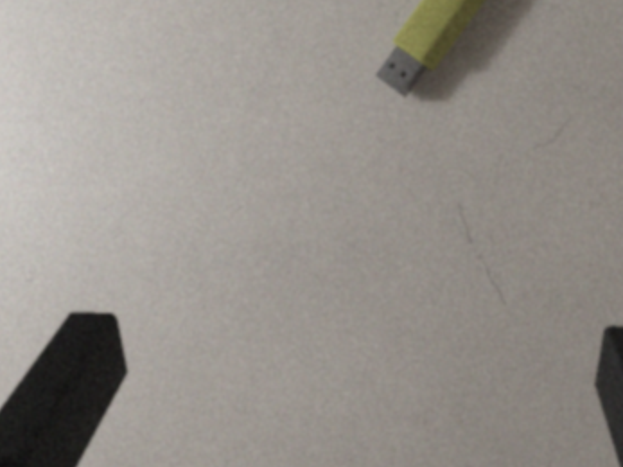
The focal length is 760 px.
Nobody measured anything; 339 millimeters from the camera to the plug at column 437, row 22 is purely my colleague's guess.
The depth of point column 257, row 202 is 272 millimeters.
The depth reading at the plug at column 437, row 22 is 238 millimeters.
